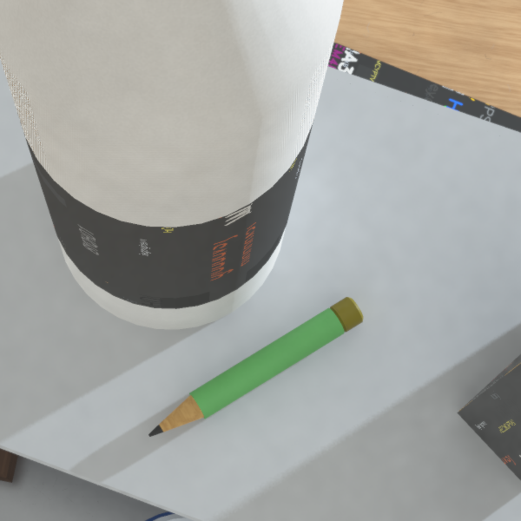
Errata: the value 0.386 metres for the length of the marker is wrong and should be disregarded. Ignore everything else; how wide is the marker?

Something like 0.011 metres.

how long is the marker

around 0.092 metres

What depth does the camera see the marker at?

Its depth is about 0.571 metres.

